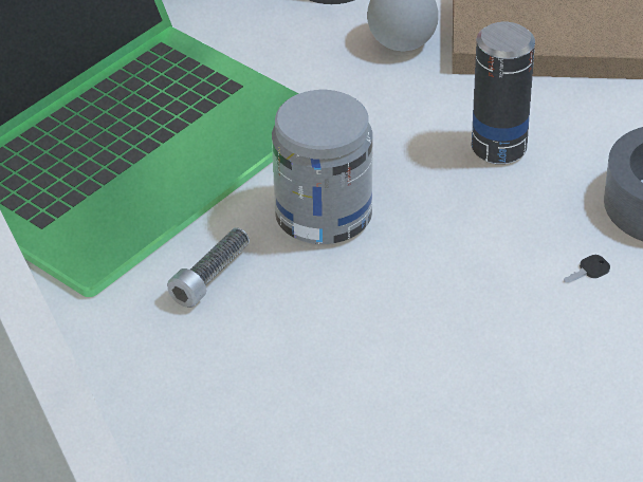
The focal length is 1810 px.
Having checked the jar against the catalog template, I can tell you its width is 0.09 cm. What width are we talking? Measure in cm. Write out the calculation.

0.09 cm can't be right, so I'll go by the picture.
Distance from the camera: about 157.2 cm
Endpoints: (273, 167), (371, 167)
Span in pixels = 371 - 273 = 98 px
Real span = distance from the camera * span in pixels / focal length = 157.2 * 98 / 1810 = 8.5 cm
